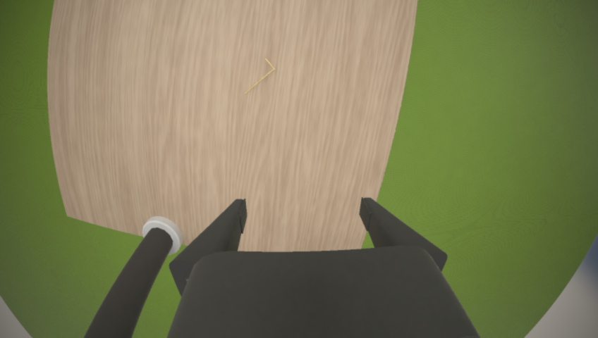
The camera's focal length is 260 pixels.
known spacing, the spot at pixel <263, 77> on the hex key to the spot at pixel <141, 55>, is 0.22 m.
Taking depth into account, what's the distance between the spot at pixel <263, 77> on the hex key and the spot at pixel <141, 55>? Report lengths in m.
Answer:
I get 0.22 m.
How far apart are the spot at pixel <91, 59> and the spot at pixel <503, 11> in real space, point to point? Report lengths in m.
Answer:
1.632 m
